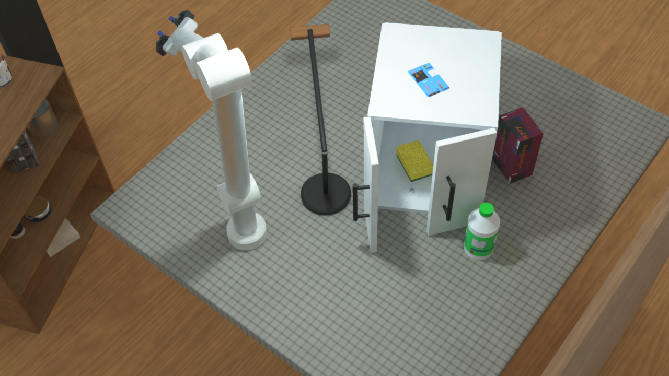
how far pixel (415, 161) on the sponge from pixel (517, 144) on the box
I get 0.8 feet.
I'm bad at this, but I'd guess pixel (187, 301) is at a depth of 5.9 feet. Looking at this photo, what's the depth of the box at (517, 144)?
It's about 6.2 feet away.
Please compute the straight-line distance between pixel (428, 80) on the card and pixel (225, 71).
I'd say 1.7 feet.
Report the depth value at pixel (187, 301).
Maybe 9.2 feet.
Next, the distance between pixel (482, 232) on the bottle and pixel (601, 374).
Somewhere around 3.5 feet.
